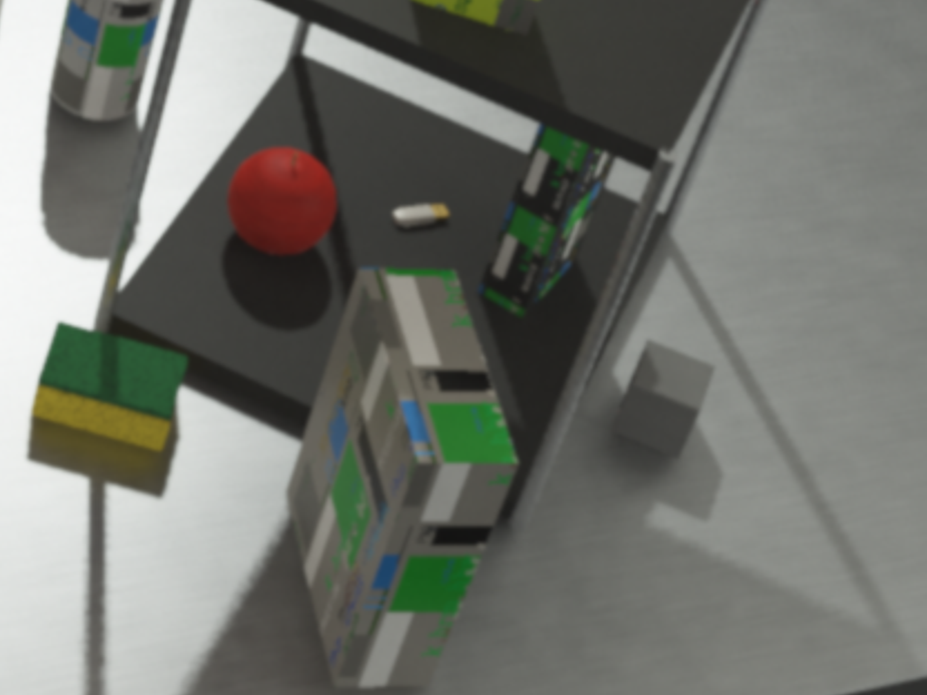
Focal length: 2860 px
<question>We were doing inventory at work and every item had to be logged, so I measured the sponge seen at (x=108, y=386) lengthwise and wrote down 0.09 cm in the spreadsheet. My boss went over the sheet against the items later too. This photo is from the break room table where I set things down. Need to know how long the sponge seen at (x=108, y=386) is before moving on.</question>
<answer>It looks closer to 0.09 meters, so I'd double-check that 0.09 cm.</answer>
